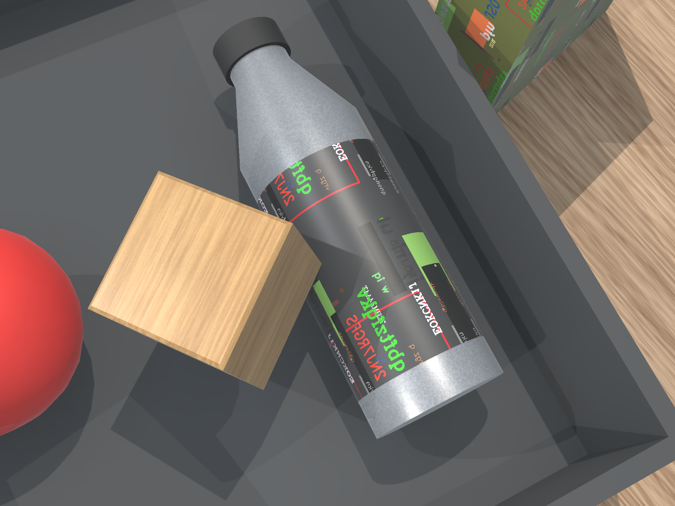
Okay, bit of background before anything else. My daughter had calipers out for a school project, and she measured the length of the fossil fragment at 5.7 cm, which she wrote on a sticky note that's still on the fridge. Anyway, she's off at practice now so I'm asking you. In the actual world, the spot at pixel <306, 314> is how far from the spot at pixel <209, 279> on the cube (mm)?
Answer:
93
